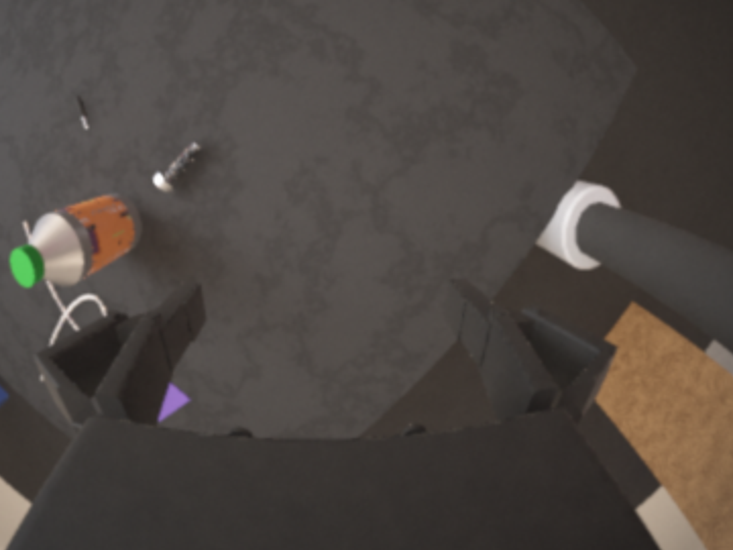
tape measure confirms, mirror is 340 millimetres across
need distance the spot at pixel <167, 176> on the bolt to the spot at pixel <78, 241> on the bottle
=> 102 millimetres
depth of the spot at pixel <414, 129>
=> 285 millimetres
